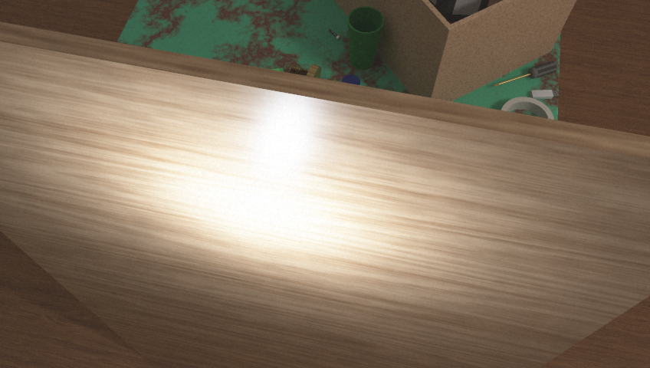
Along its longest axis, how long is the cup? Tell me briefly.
around 11.8 cm
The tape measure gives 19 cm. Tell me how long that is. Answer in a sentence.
That's given as 19 cm.
